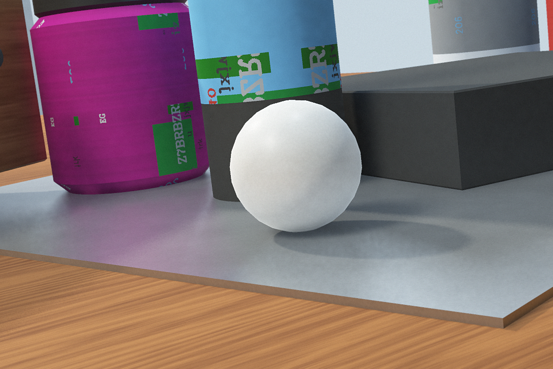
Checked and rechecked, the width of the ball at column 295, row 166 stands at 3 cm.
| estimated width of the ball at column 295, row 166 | 3 cm |
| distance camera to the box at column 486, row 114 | 24 cm |
